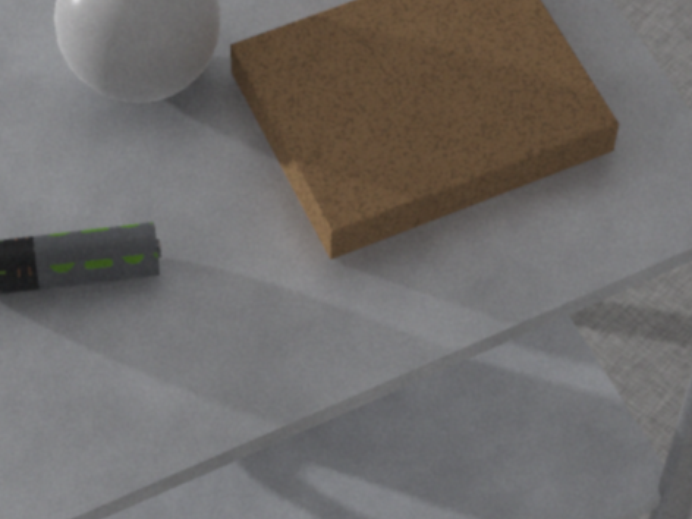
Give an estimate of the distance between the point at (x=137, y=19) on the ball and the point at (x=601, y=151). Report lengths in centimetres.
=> 19.4
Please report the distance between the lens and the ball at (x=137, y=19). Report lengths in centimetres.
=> 89.6
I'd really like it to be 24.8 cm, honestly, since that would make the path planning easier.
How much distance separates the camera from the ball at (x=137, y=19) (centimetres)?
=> 89.6
